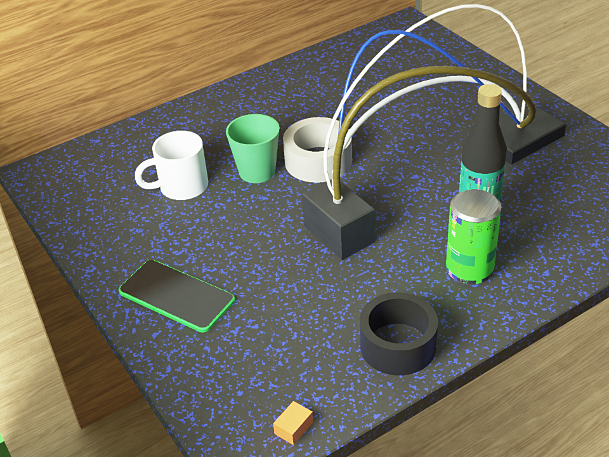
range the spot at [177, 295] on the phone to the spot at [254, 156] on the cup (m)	0.266
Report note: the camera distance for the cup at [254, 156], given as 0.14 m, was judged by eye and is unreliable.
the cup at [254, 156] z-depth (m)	1.41
